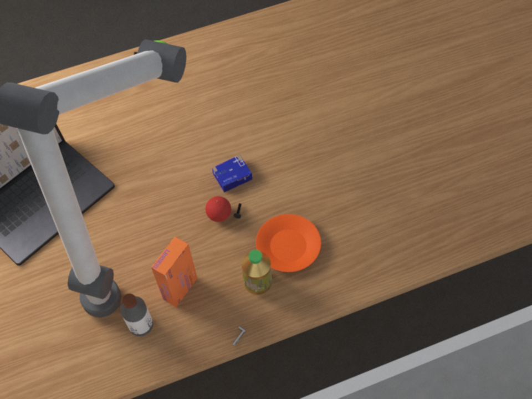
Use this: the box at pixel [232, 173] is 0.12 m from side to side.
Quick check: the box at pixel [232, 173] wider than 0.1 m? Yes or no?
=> Yes
